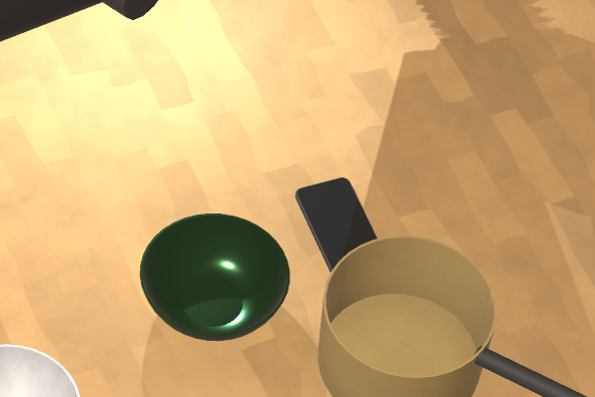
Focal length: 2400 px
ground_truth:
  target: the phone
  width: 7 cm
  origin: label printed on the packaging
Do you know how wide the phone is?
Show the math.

Physical size ≈ 7.0 cm (as stated)
Answer: 7.0 cm
